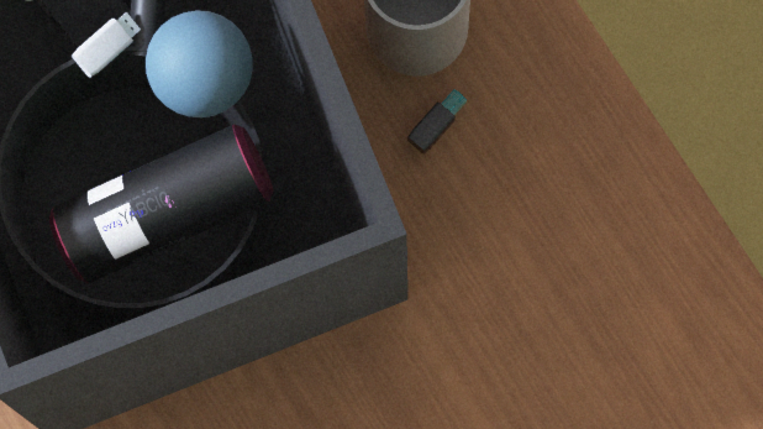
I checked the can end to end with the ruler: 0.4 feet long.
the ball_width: 0.2 feet
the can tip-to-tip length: 0.4 feet
